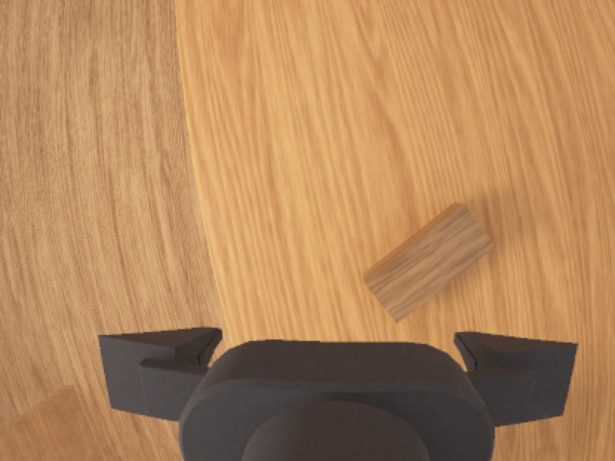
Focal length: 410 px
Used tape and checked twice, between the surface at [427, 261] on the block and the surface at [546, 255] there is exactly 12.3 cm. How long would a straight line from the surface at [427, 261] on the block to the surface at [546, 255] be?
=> 12.3 cm
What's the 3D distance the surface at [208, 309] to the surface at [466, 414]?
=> 140.5 cm
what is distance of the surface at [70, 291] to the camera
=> 149.5 cm
